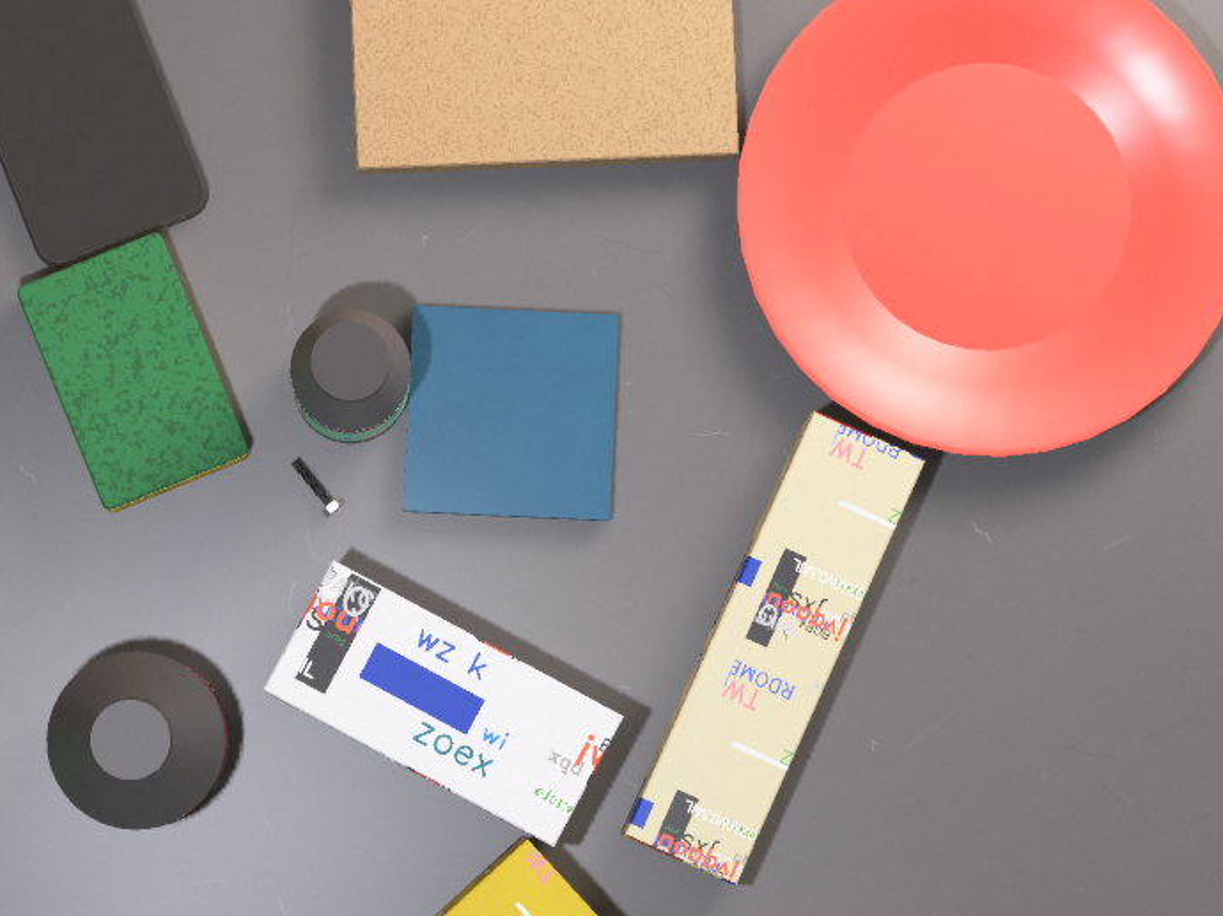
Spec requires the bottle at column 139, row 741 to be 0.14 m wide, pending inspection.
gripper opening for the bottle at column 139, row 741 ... 0.07 m
